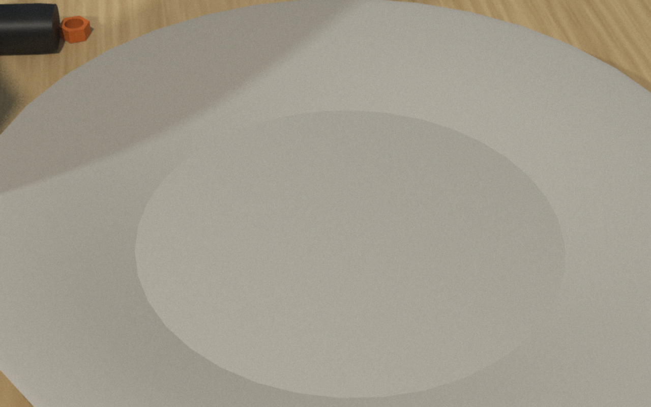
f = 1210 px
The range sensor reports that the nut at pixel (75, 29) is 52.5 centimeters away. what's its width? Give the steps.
Depth = 52.5 cm (from the question)
Opposite edges: (59, 31), (90, 27)
Span in the image = √((90 − 59)² + (31 − 27)²) = 31 px
True span = depth × span in the image ÷ focal length = 52.5 × 31 ÷ 1210 = 1.3 cm
